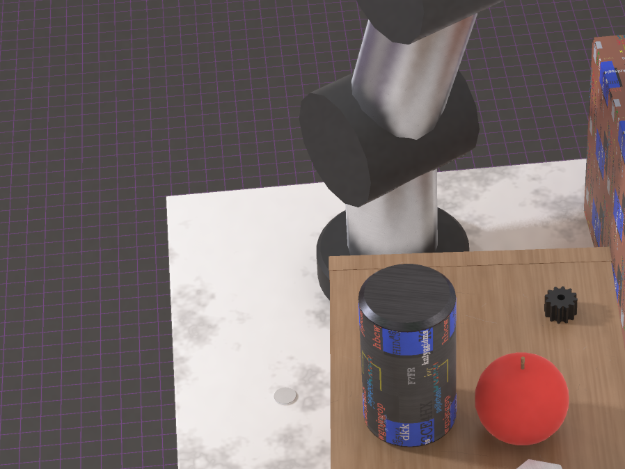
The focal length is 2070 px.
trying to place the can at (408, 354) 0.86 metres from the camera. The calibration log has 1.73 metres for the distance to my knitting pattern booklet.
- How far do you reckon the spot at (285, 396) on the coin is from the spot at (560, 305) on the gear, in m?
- 0.32 metres.
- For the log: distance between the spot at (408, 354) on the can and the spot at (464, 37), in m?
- 0.32 metres.
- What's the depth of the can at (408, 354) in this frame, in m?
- 1.39 metres.
